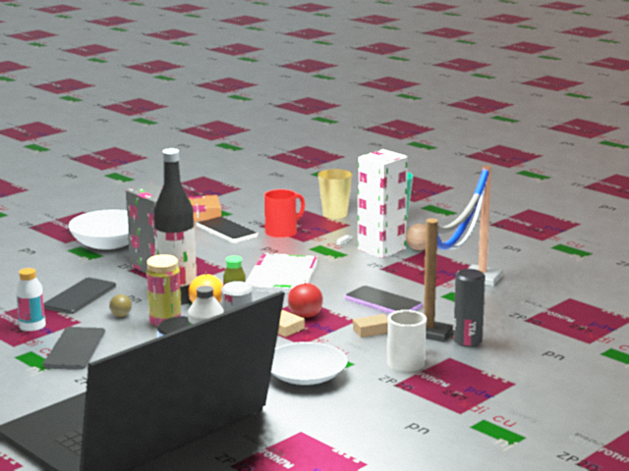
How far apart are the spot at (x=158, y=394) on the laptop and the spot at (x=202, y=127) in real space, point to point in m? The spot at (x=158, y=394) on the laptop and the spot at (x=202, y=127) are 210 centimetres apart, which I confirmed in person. It comes to 2.1 m.
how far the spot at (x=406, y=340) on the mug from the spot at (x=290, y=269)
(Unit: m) It comes to 0.55 m.
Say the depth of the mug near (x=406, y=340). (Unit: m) 2.5 m.
